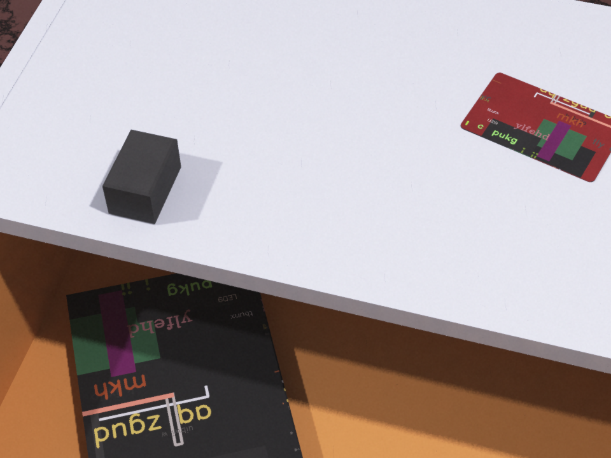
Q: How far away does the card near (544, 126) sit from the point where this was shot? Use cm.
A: 69.6 centimeters from the camera.
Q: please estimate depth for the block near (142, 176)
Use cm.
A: 64.2 centimeters, roughly.
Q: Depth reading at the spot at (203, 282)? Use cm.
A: It's roughly 80.2 centimeters from the lens.
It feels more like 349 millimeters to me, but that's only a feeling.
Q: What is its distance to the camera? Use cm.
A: It's about 80.2 centimeters away.
